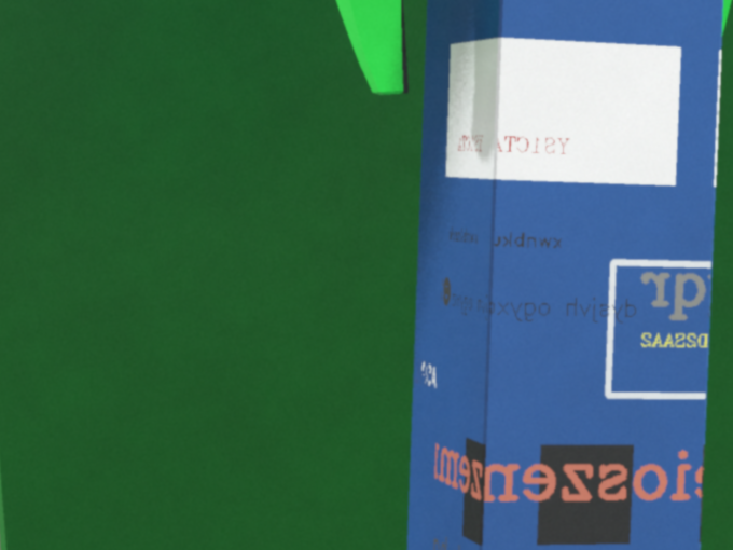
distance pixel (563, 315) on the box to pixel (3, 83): 0.28 m
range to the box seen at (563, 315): 0.66 m
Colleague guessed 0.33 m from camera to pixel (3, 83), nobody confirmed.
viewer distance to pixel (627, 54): 0.66 m
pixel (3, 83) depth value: 0.85 m
